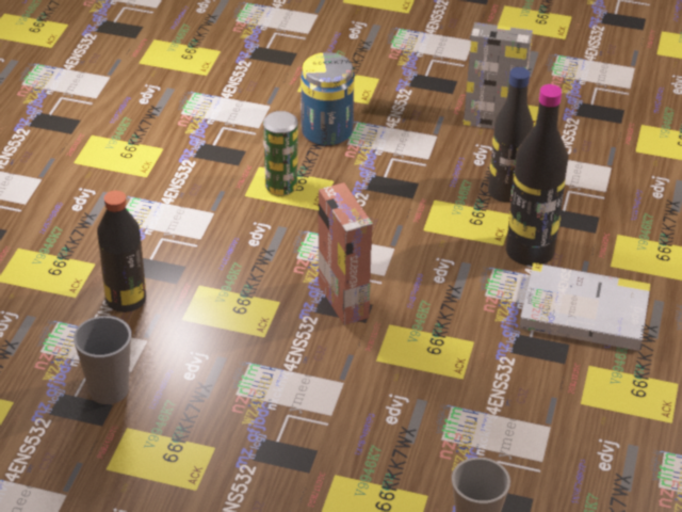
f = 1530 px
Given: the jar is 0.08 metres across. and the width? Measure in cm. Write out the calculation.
Actual span ≈ 8.0 cm (from the question)
Answer: 8.0 cm
